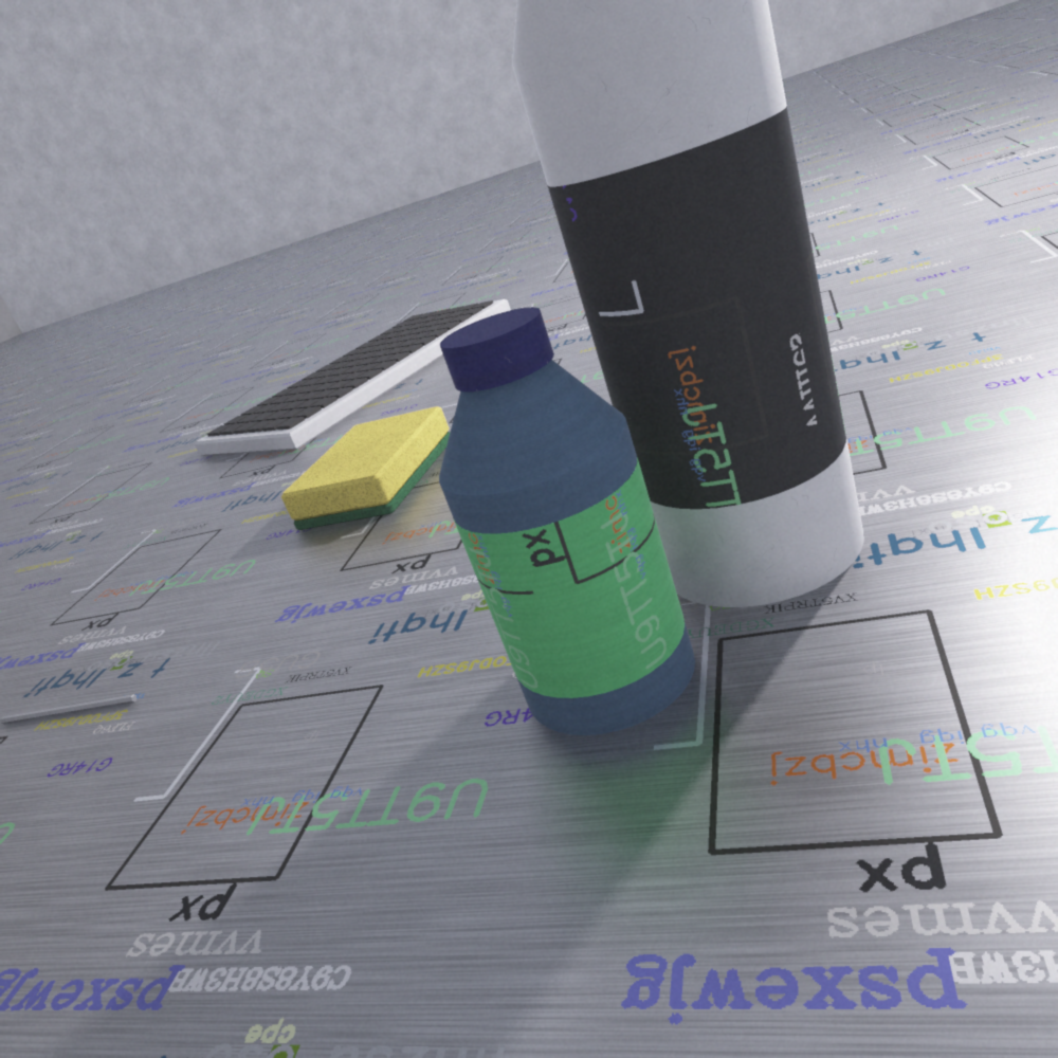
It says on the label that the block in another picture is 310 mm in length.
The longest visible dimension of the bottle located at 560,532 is 130 mm.
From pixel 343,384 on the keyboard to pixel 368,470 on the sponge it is 276 mm.
